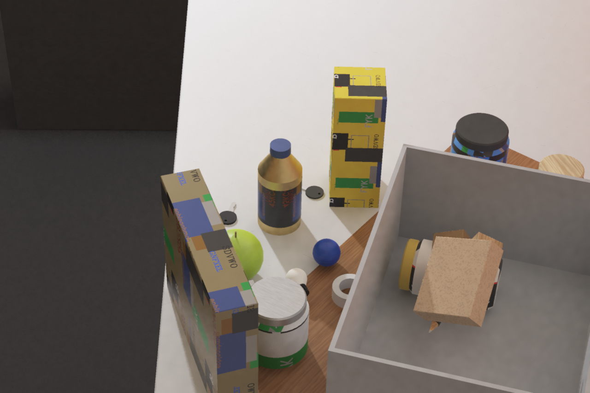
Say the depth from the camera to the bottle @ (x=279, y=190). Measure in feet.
6.2 feet.
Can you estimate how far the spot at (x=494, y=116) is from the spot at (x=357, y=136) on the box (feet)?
0.7 feet.
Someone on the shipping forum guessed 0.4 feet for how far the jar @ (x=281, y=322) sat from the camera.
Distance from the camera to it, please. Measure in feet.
5.6 feet.
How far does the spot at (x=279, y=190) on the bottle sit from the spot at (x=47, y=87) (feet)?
4.5 feet.
